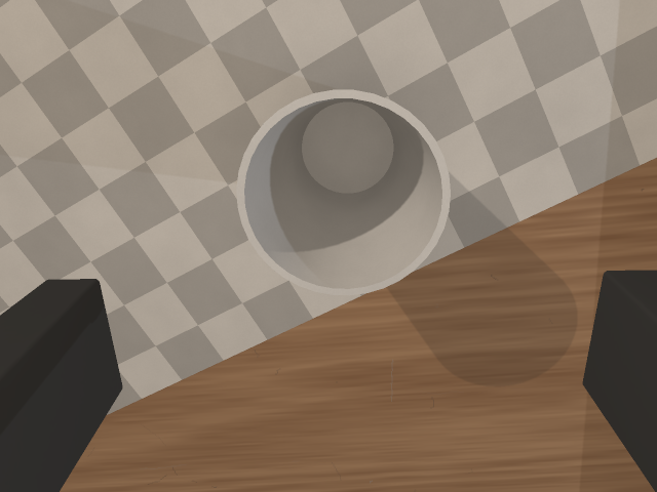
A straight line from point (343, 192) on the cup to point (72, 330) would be 22.7 cm long.
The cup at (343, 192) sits 29.9 cm from the camera.
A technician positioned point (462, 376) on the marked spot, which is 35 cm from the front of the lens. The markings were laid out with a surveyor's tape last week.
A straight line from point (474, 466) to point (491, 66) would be 27.5 cm long.
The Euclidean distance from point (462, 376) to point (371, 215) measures 14.7 cm.
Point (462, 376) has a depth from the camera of 35 cm.
